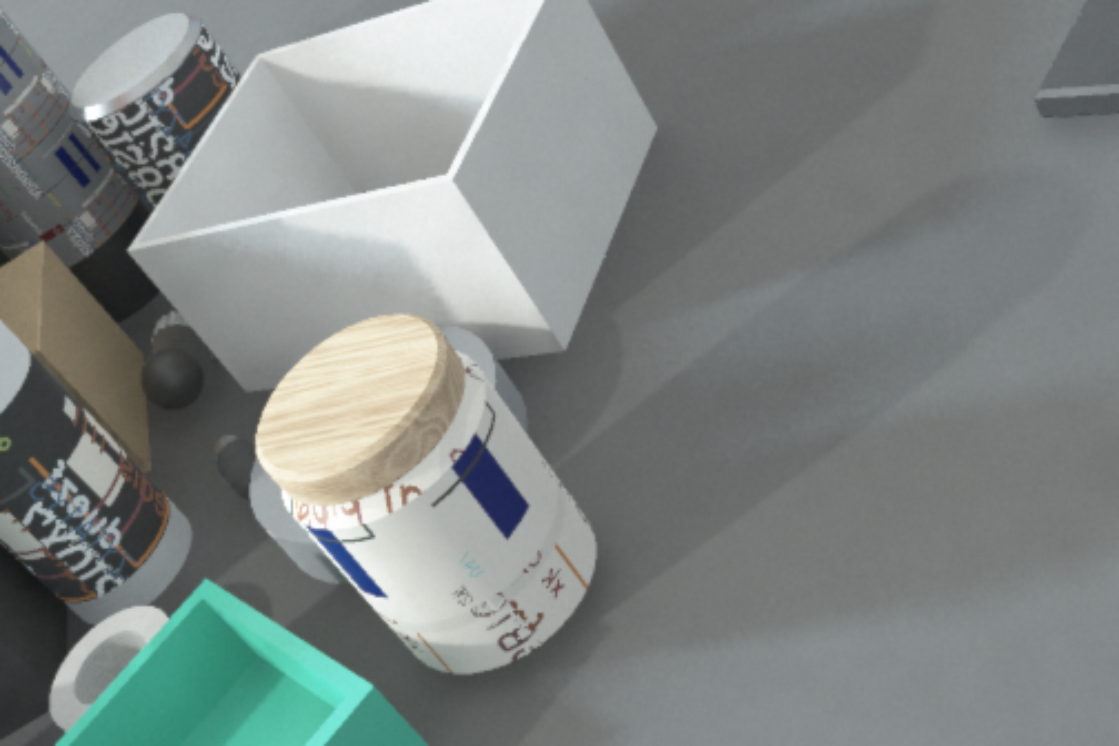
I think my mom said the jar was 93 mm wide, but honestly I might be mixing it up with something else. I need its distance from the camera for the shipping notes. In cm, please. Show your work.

Actual size ≈ 6.7 cm
Edges: (342, 569), (515, 420)
Apparent size = √((515 - 342)² + (569 - 420)²) = 228 px
Focal length ≈ 1570 px
Distance from the camera = focal length · actual size / apparent size = 1570 · 6.7 / 228 = 46.1 cm
